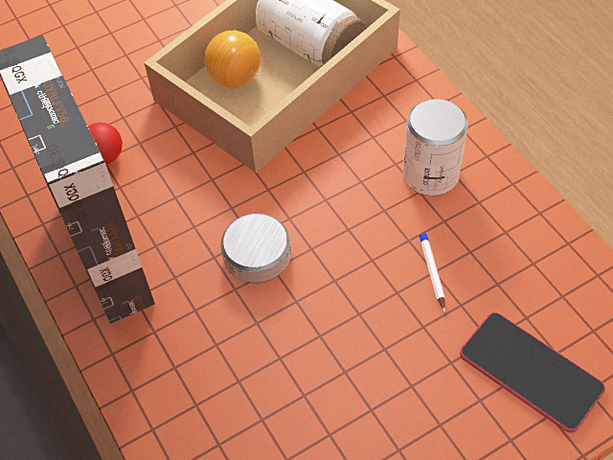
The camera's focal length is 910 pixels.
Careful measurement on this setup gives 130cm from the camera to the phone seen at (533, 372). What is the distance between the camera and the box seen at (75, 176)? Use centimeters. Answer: 110.1cm
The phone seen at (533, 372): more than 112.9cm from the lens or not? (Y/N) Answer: Y
